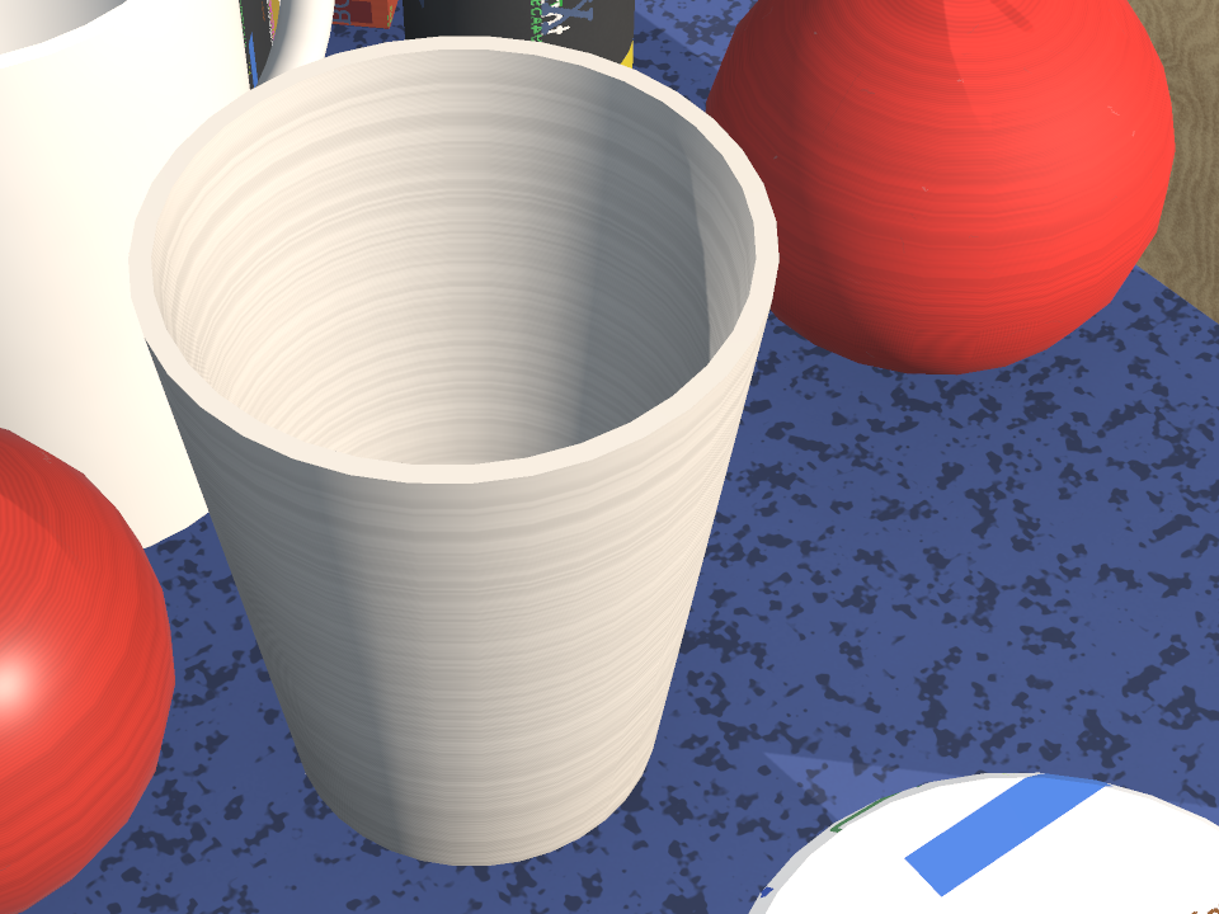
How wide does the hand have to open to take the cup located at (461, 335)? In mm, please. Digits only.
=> 79
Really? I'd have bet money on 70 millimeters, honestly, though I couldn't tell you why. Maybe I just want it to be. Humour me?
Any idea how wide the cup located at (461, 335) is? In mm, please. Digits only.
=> 79
